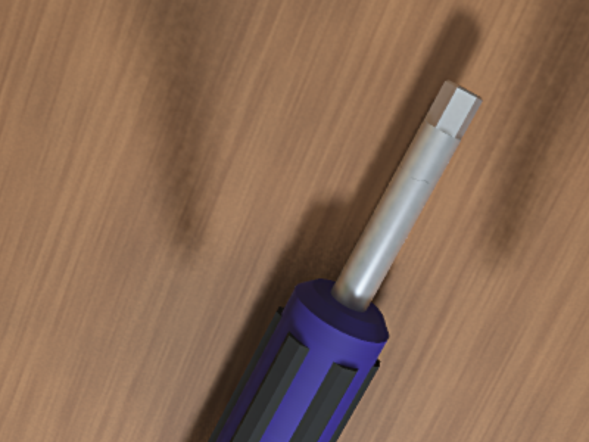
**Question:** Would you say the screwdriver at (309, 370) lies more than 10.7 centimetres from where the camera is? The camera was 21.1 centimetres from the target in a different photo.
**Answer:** Yes

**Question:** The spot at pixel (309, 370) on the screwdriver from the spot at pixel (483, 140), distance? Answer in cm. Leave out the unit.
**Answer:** 6.7

